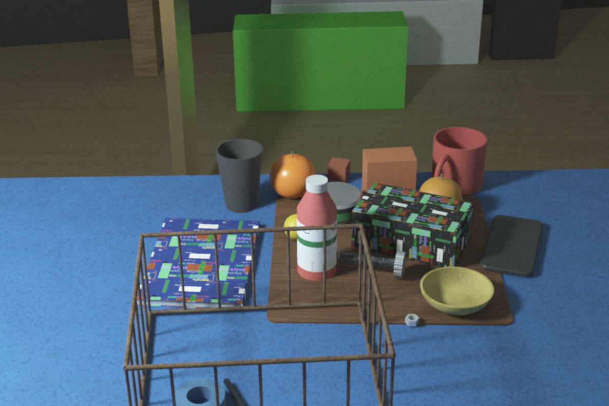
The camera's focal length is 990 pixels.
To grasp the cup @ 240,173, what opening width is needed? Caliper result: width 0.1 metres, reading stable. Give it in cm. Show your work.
Real size: about 10.0 cm (from the question)
So the width is 10.0 cm.
